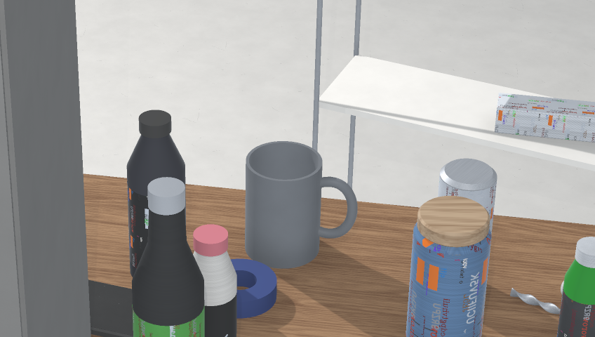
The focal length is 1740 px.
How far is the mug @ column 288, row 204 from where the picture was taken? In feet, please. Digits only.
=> 5.4
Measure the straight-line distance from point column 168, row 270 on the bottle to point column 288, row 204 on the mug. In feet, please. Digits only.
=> 0.9
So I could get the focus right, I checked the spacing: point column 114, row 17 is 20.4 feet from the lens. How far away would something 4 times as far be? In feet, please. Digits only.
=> 81.6
